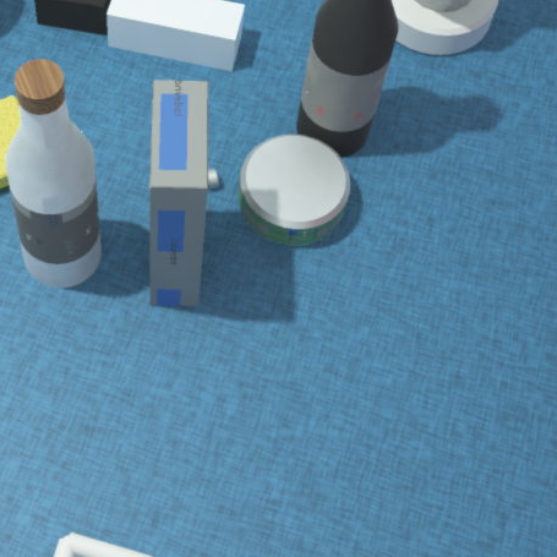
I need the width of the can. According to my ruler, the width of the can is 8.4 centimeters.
8.4 centimeters

